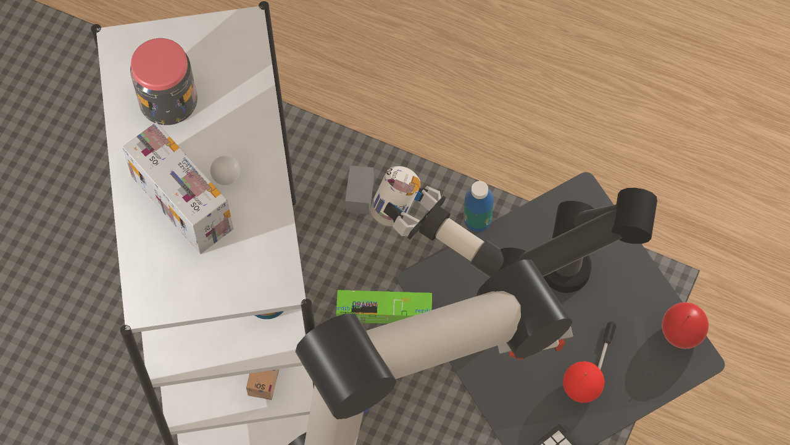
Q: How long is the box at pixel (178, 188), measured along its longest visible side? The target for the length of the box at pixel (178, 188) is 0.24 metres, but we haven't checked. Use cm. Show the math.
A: Depth ≈ 264.7 cm
Edge pixels: (134, 138), (222, 237)
Apparent span = √((222 - 134)² + (237 - 138)²) = 132 px
Focal length ≈ 1860 px
Actual span = depth × apparent span / focal length = 264.7 × 132 / 1860 = 18.8 cm
